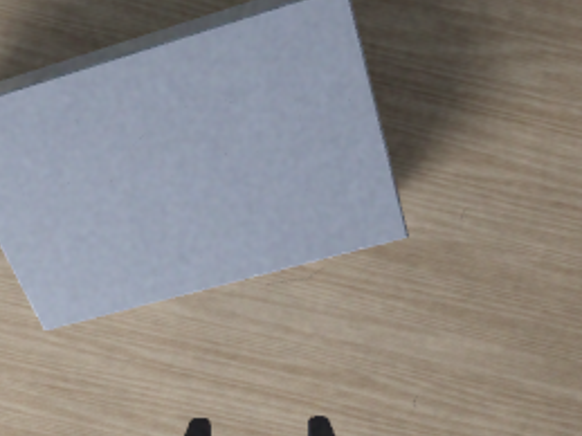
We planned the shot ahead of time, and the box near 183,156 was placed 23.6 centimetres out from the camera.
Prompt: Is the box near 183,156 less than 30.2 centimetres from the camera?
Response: Yes.

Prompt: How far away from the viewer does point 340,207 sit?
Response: 24.5 centimetres from the camera.

